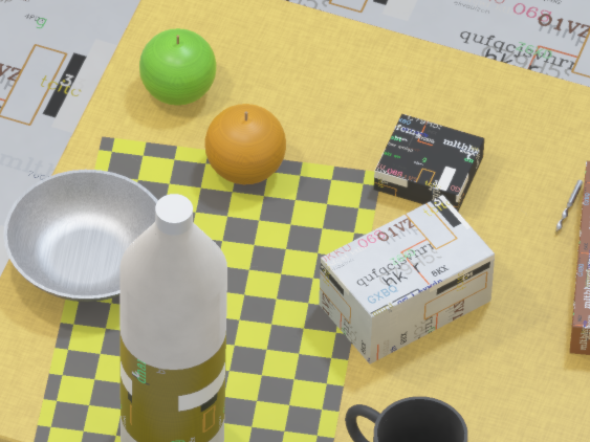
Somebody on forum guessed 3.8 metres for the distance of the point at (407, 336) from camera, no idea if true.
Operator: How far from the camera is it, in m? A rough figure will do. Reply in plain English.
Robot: 4.7 metres from the camera.
